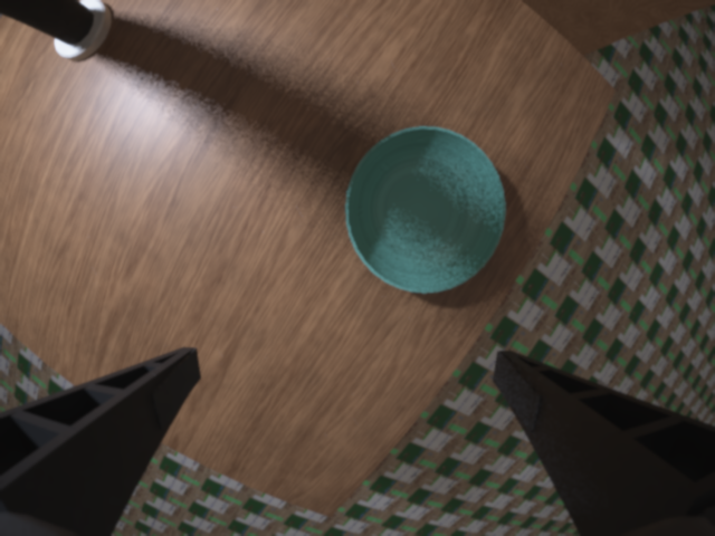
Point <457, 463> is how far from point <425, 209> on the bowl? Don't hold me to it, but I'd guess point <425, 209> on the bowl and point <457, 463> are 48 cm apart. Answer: About 164.7 cm.
